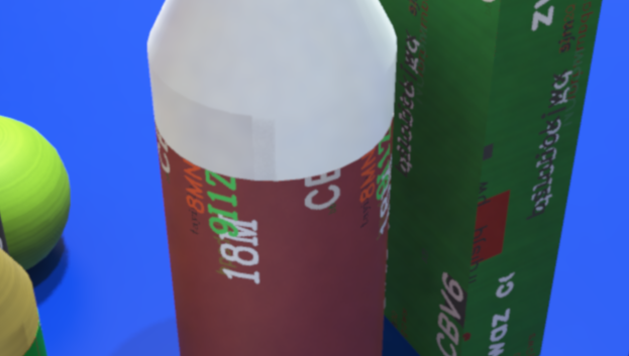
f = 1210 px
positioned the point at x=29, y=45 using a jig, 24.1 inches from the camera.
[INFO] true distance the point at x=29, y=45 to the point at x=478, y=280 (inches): 12.1
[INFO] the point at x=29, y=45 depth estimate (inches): 24.1
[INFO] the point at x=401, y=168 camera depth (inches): 16.2
